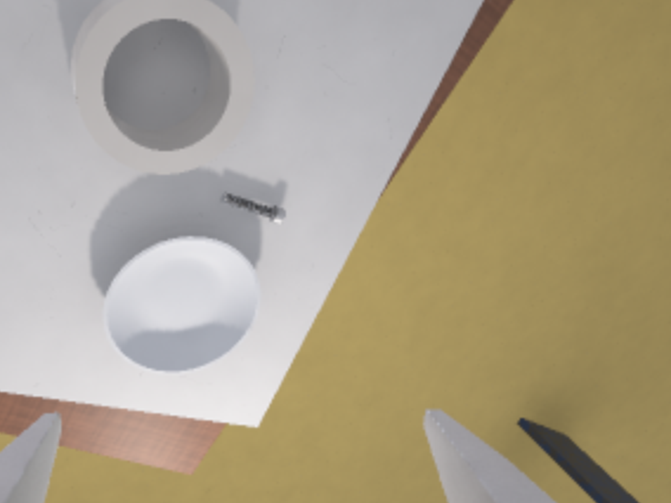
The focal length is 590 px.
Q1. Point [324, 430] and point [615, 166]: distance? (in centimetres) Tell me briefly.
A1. Roughly 118.5 centimeters.

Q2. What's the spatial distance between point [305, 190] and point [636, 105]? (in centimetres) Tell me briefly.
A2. That's roughly 166.9 centimeters.

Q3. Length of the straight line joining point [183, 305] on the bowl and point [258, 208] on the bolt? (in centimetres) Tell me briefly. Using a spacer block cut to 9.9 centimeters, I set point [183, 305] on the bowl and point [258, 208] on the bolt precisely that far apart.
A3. 9.9 centimeters, going by the figure you gave.

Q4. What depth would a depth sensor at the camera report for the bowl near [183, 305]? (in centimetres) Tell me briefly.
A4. 45.3 centimeters.

